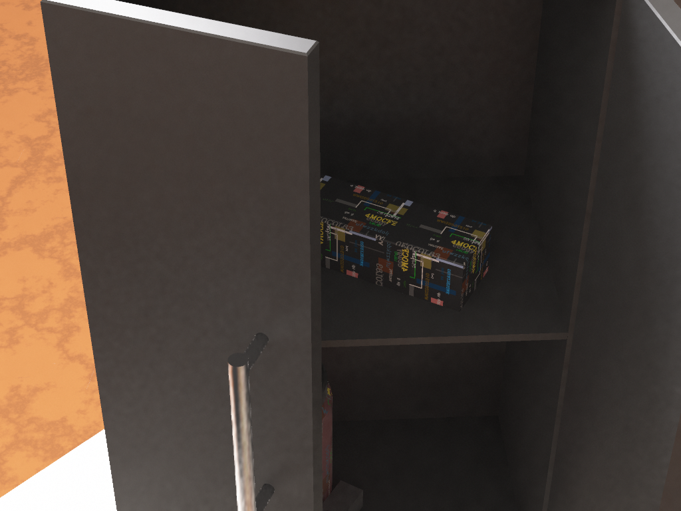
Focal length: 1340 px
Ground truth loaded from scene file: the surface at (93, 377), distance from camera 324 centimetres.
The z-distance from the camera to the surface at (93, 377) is 324 centimetres.
